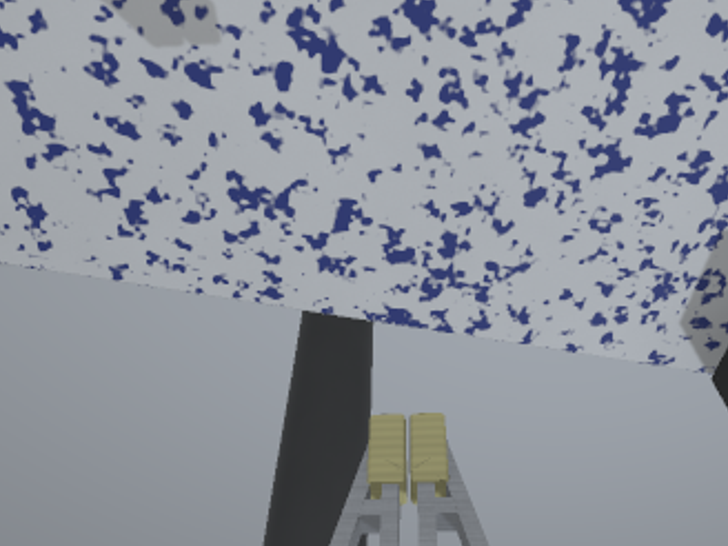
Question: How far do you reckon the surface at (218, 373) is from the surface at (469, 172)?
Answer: Somewhere around 37.1 in.

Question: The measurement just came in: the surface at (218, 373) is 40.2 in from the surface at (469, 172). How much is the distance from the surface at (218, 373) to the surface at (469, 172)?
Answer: Based on your figure, 40.2 in.

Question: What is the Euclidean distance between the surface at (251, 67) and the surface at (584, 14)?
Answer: I get 3.4 in.

